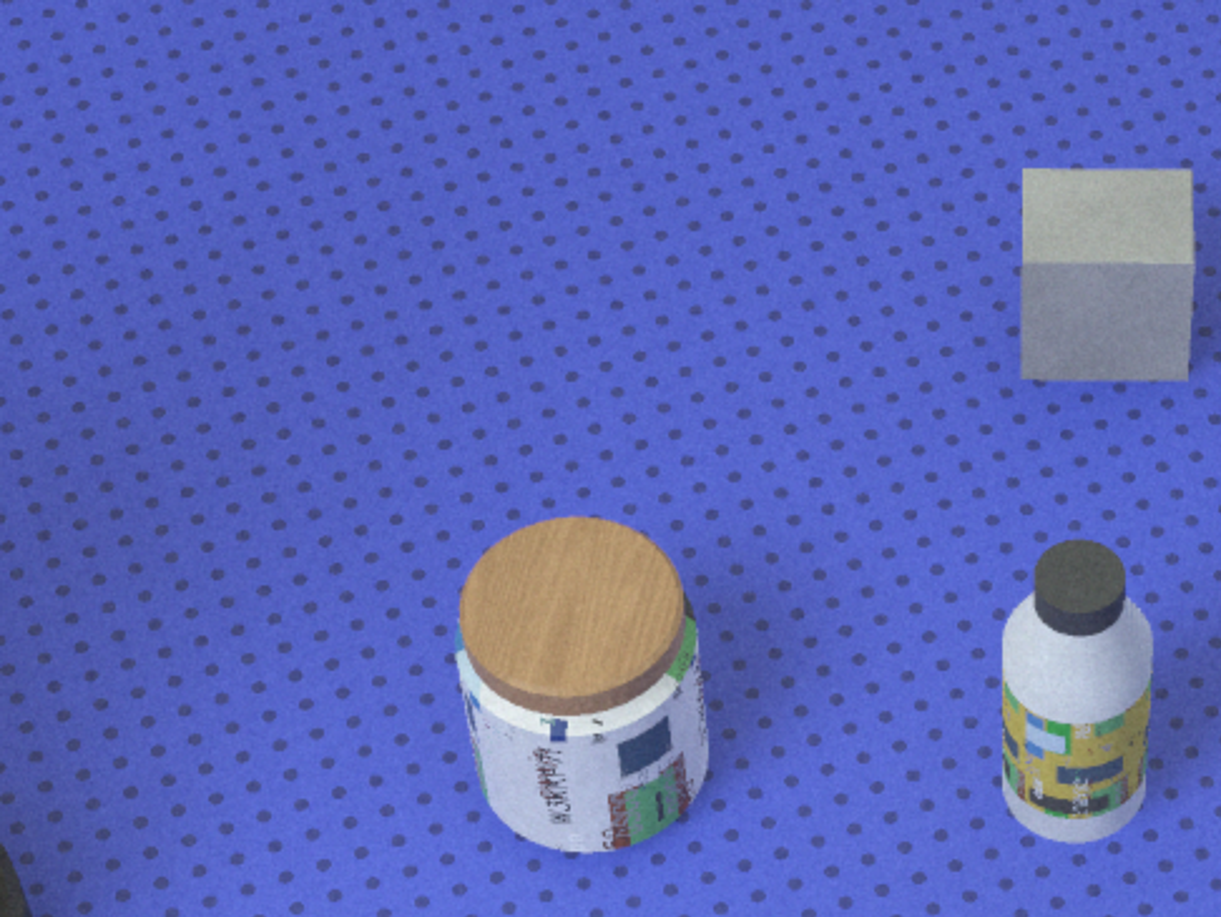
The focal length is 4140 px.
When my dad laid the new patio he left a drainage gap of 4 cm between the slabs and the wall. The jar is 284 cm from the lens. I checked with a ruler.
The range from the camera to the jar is 284 cm.
